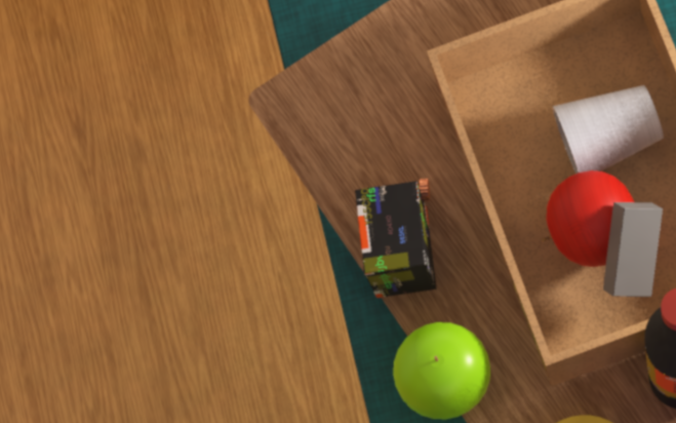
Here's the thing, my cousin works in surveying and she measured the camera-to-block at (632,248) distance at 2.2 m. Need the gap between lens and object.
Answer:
It's 2.2 m away.
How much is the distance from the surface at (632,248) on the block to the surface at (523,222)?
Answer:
Straight line: 0.15 m.
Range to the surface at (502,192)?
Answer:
The depth is 2.33 m.
